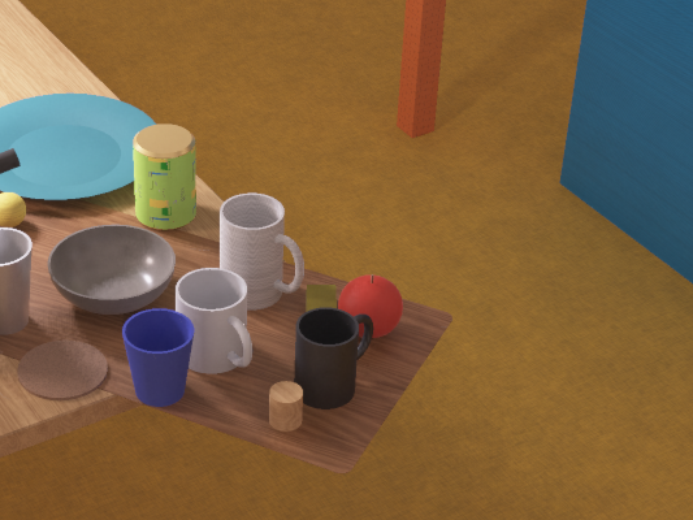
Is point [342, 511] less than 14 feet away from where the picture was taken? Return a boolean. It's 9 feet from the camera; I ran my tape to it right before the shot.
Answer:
True
